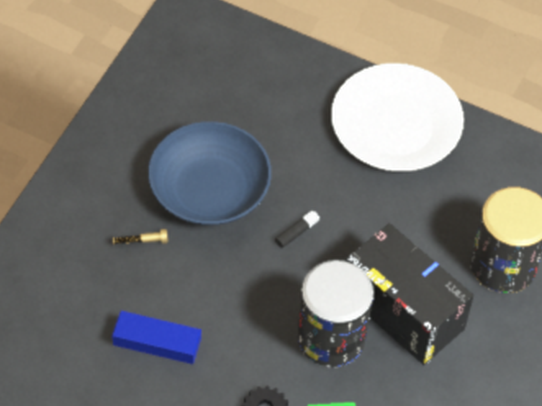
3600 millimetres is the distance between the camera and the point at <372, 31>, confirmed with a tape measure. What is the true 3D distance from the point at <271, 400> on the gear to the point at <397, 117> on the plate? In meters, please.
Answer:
0.43 m.
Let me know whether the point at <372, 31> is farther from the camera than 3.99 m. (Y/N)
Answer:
N.
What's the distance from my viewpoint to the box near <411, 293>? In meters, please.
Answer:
2.07 m.
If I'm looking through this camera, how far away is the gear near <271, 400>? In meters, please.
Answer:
2.07 m.
